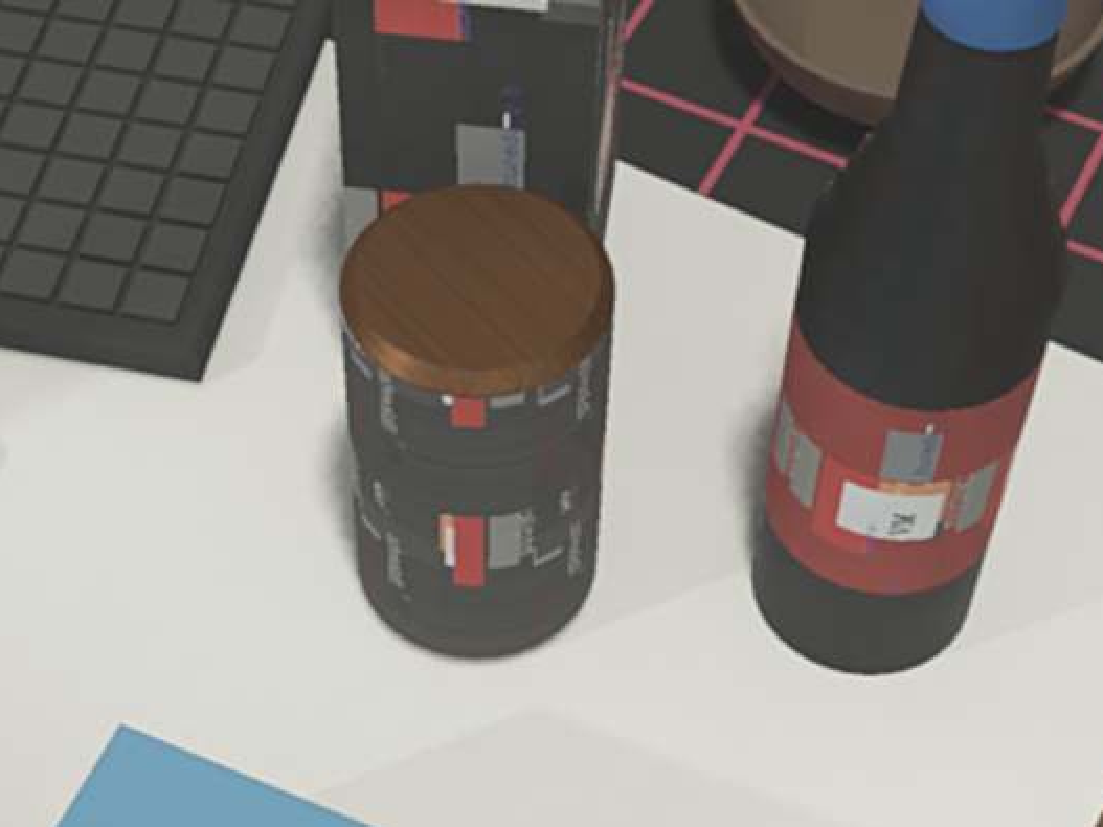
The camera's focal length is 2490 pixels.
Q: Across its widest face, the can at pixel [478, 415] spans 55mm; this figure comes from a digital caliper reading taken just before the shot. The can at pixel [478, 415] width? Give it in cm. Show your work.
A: Actual size ~ 5.5 cm (your figure)
Answer: 5.5 cm
